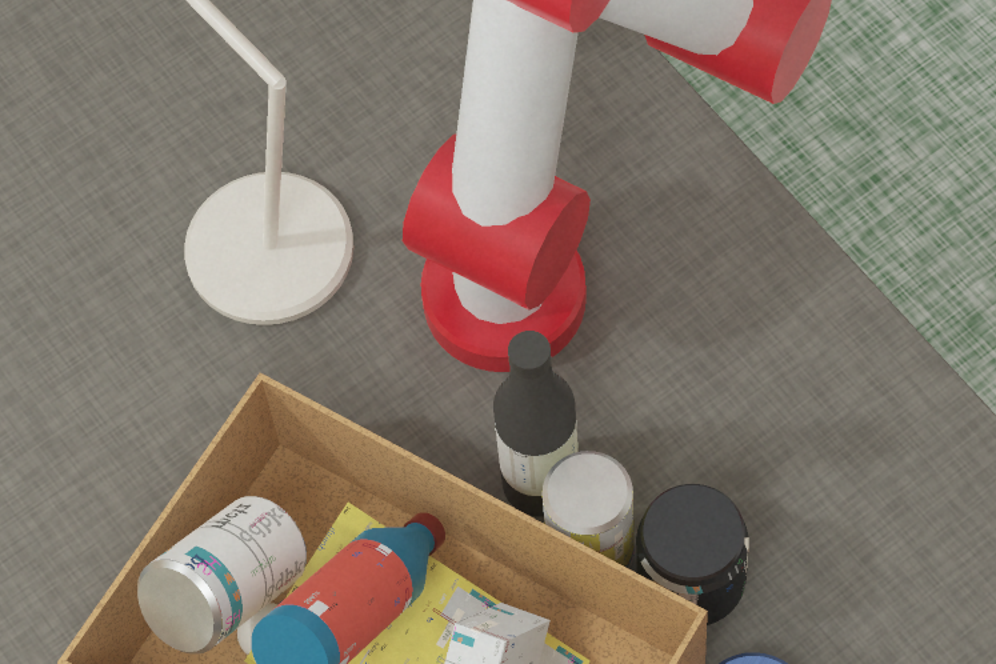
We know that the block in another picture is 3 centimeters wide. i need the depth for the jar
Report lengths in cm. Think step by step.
Physical size ≈ 9.0 cm
Edges: (647, 508), (744, 580)
Size in pixels = √((744 - 647)² + (580 - 508)²) = 121 px
Focal length ≈ 2880 px
Distance from the camera = focal length · physical size / size in pixels = 2880 · 9.0 / 121 = 214.2 cm
